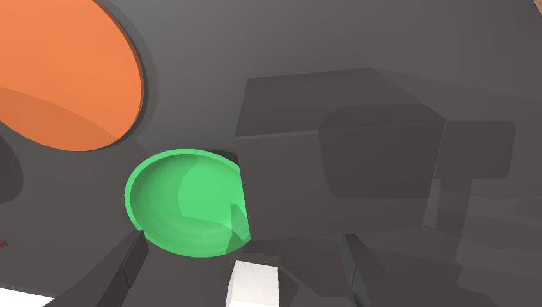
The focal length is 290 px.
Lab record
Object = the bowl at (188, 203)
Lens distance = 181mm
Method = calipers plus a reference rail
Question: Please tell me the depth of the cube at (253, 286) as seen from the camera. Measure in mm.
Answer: 197

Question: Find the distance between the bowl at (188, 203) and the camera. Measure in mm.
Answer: 181

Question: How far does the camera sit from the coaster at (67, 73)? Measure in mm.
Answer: 142

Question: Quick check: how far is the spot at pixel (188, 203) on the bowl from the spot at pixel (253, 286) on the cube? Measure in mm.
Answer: 73

